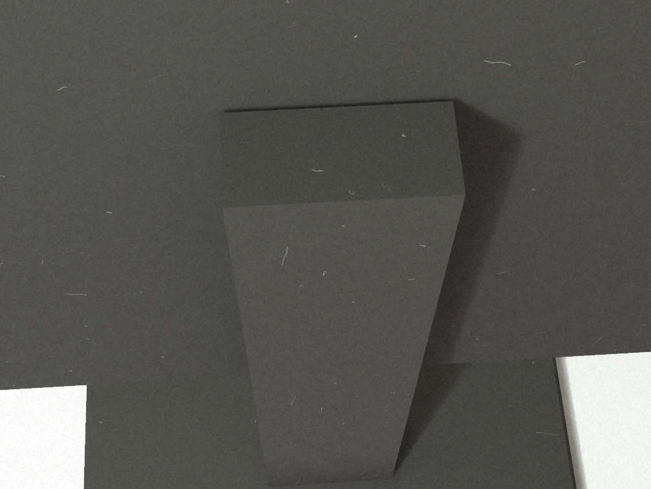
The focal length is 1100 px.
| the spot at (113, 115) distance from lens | 259 mm |
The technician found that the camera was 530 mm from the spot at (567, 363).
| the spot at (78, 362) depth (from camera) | 409 mm |
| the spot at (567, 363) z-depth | 530 mm |
